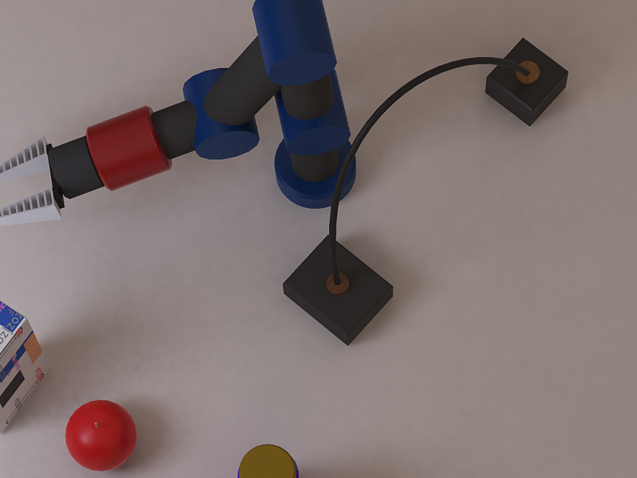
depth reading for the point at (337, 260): 2.48 m
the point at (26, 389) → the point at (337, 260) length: 0.37 m
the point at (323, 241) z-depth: 2.49 m
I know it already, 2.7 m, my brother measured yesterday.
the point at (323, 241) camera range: 2.7 m
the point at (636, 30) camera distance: 2.83 m
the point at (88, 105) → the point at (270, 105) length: 0.23 m
